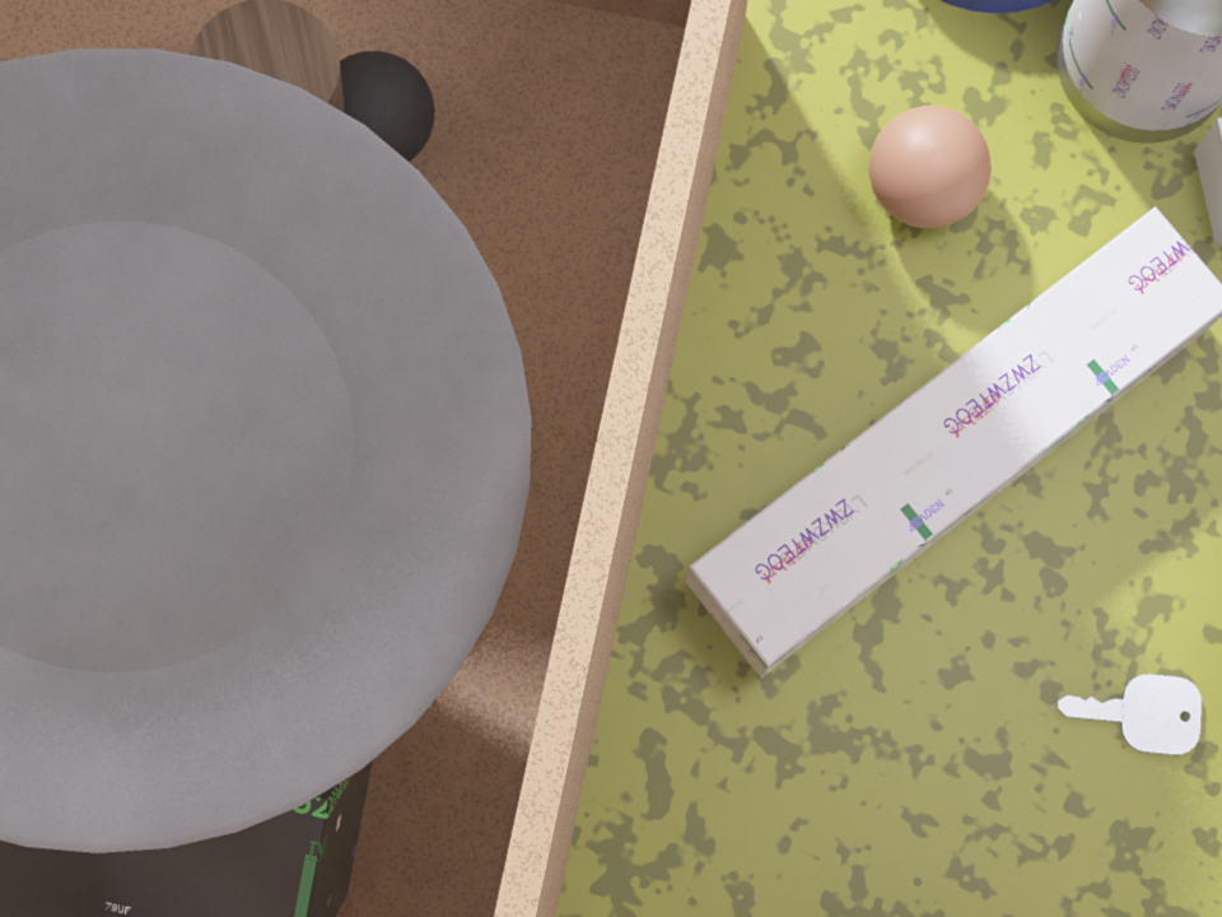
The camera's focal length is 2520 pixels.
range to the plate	69.2 cm.
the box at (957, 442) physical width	4.4 cm.
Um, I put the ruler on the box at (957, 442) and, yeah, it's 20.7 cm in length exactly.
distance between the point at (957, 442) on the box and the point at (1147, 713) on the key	11.7 cm.
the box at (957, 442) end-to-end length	20.7 cm.
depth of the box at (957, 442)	85 cm.
